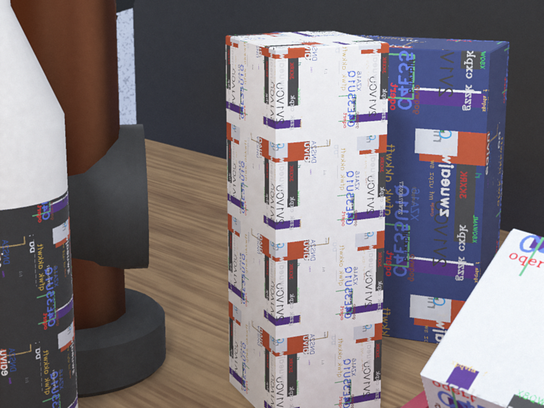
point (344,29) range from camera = 50.4 in
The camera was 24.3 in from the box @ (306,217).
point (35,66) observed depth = 20.9 in
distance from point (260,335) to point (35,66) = 8.1 in
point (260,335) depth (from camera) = 25.5 in
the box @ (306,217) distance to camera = 24.3 in
